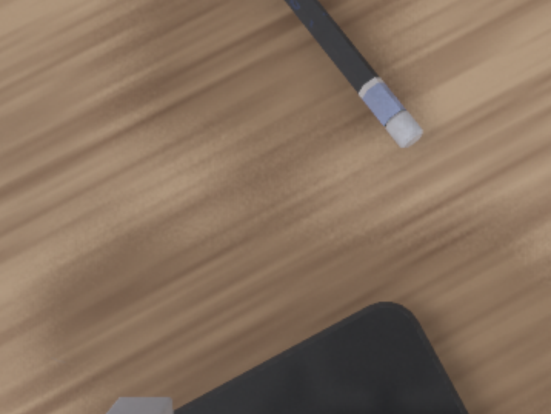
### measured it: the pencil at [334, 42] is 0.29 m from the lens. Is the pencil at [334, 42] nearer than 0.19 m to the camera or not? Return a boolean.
false

